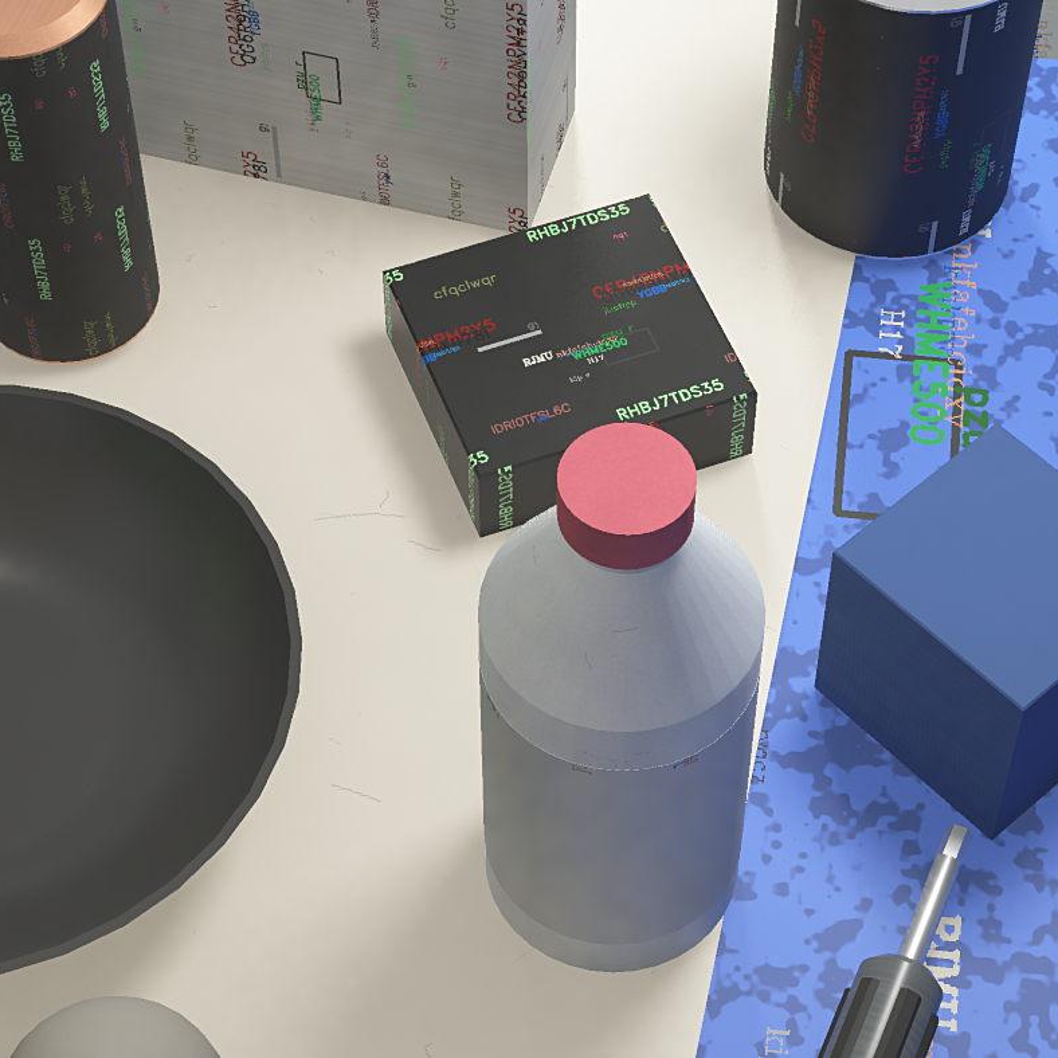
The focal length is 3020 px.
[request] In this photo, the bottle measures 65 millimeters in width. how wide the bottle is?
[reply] 65 millimeters
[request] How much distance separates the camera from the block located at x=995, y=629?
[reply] About 771 millimeters
